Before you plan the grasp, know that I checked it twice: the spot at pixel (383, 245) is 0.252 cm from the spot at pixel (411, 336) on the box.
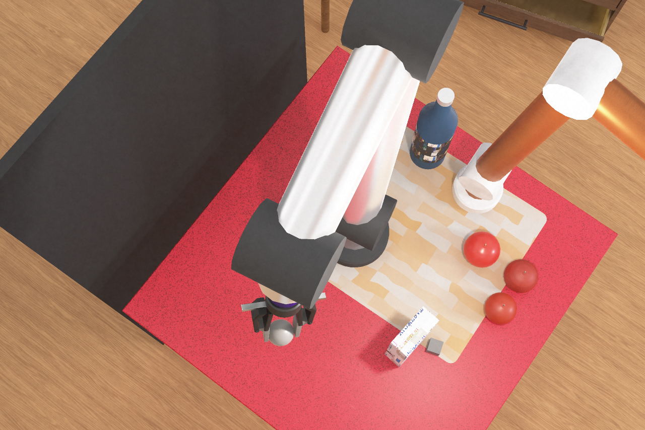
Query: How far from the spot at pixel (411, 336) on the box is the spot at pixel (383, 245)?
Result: That 0.252 cm doesn't fit this picture. I'd estimate 0.252 m.
